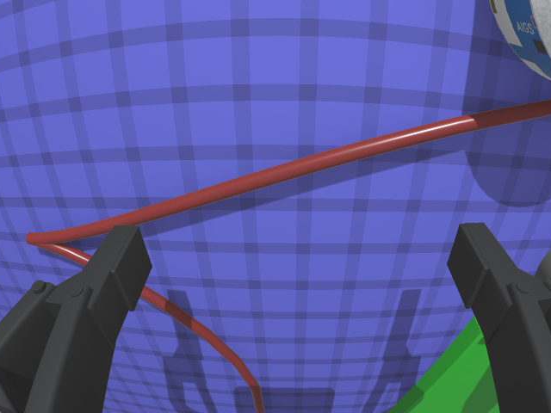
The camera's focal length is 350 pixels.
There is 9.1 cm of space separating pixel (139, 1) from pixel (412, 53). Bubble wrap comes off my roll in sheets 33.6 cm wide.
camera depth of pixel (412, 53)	10.1 cm
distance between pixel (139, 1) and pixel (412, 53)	9.1 cm
